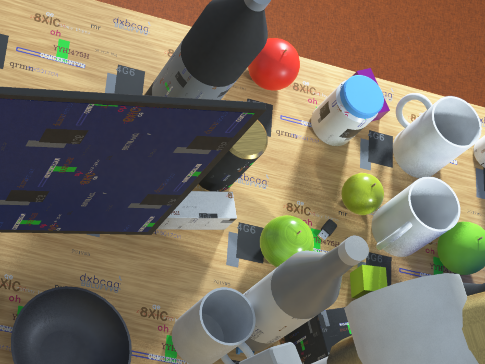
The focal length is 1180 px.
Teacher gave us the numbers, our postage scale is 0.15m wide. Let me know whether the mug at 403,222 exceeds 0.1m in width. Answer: No.
